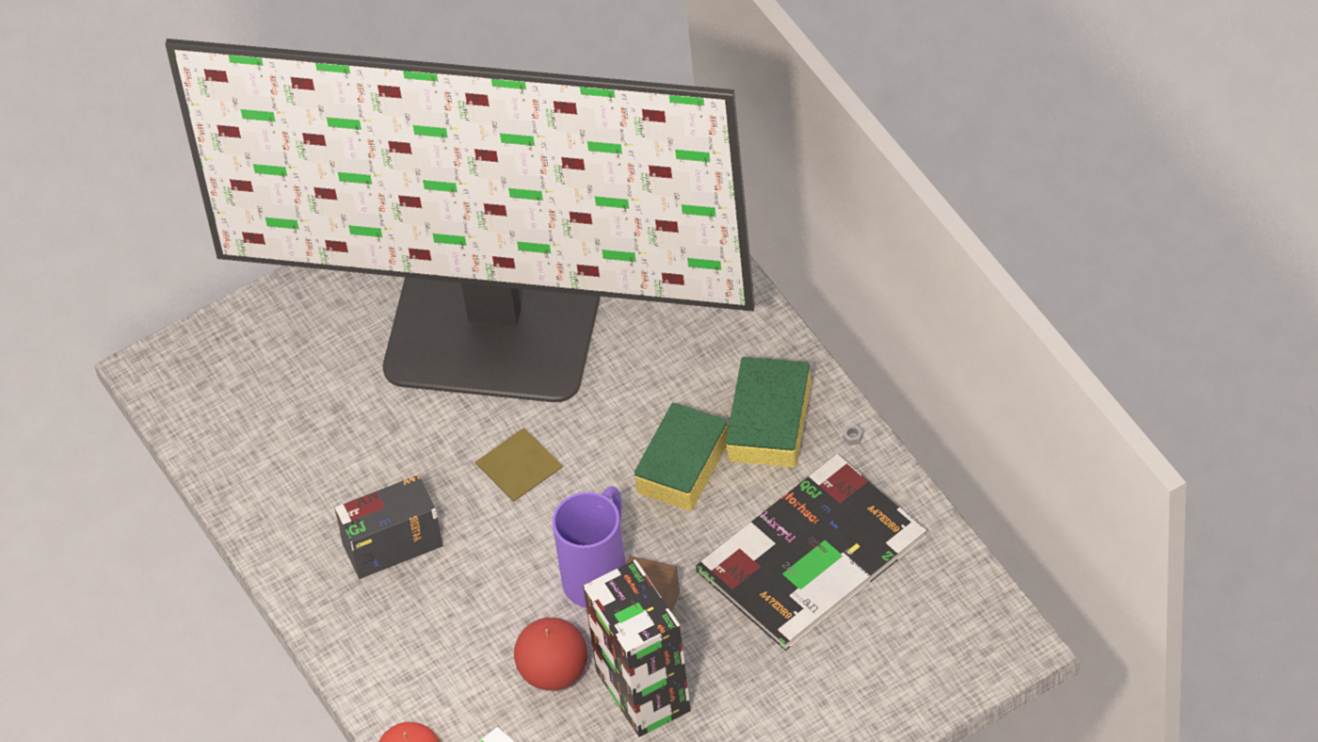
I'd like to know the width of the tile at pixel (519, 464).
0.07 metres
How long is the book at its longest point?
0.21 metres
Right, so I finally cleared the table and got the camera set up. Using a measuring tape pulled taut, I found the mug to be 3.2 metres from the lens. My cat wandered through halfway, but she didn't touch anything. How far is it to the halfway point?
1.6 metres
